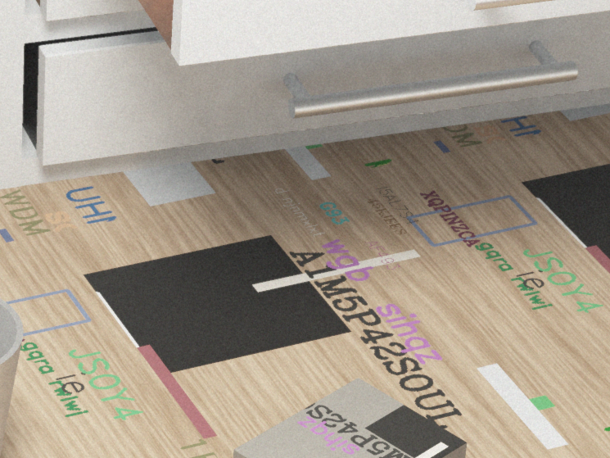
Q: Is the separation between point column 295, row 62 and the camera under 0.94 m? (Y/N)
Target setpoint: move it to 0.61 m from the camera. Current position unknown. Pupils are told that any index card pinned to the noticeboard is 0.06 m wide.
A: N.
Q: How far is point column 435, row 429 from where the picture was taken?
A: The depth is 1.53 m.
